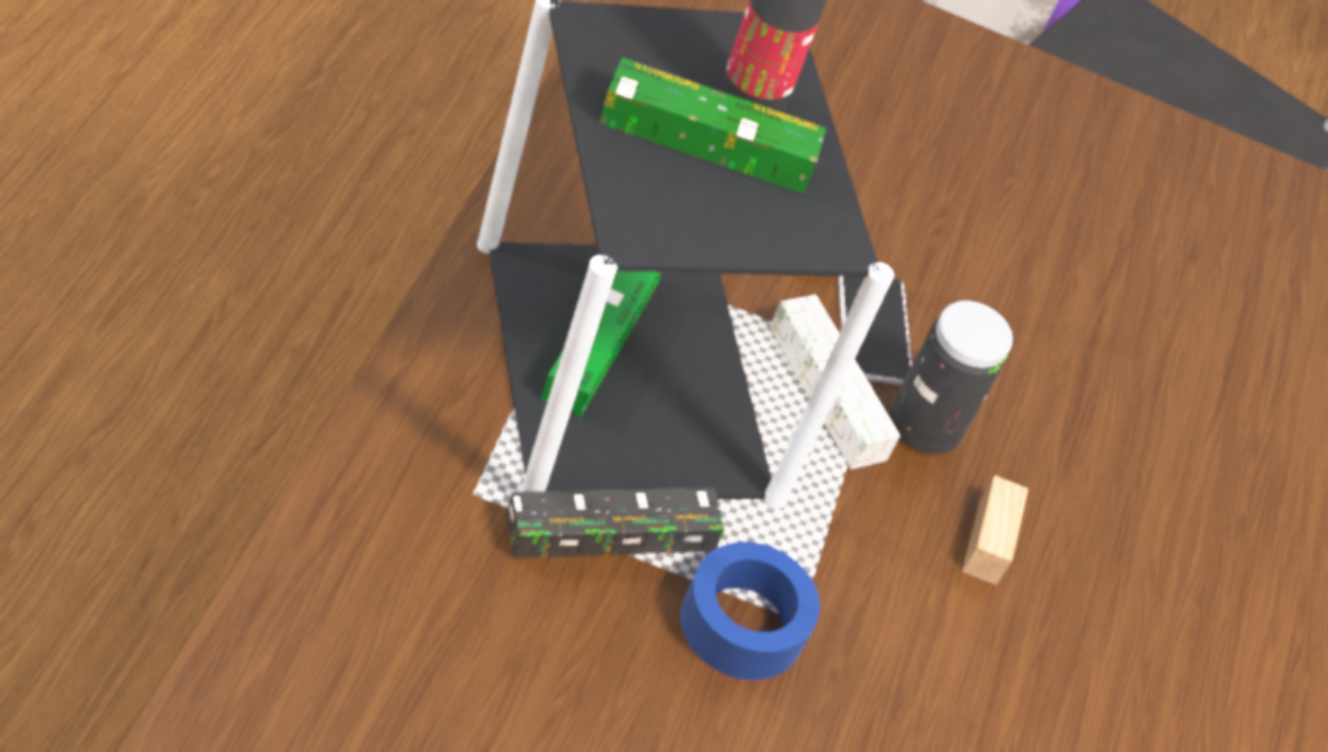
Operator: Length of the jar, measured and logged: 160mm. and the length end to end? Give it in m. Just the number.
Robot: 0.16
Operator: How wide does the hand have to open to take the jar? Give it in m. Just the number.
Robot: 0.08
